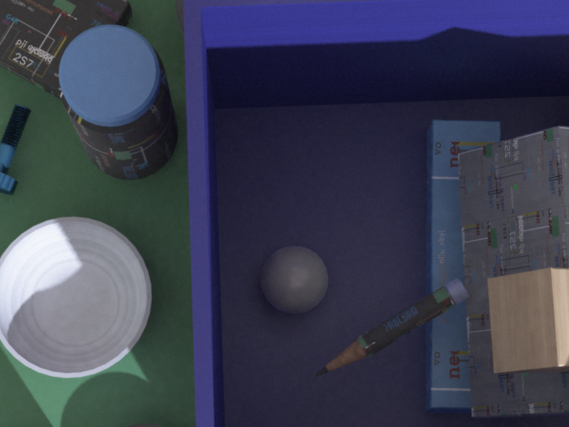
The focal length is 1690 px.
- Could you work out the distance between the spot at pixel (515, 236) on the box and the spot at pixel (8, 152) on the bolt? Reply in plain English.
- Around 334 millimetres, point to point.
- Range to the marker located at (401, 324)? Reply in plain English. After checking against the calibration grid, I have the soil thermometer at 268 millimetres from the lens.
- About 1016 millimetres.
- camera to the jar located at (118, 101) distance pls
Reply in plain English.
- Roughly 964 millimetres.
